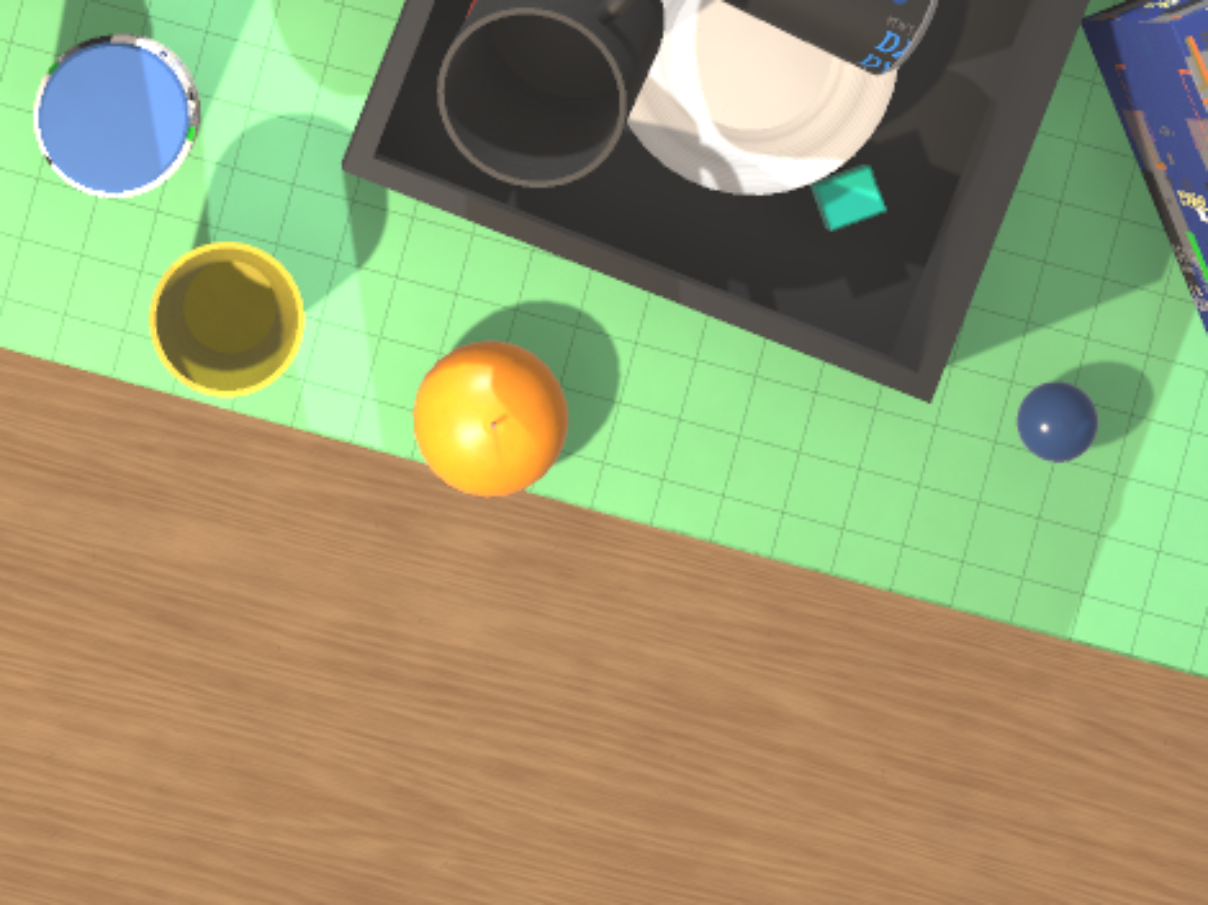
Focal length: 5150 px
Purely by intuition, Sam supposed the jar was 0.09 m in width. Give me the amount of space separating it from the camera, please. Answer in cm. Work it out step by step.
Actual size ≈ 7.8 cm
Edges: (34, 115), (199, 115)
Apparent size = 199 - 34 = 165 px
Distance = focal length · actual size / apparent size = 5150 · 7.8 / 165 = 243.5 cm
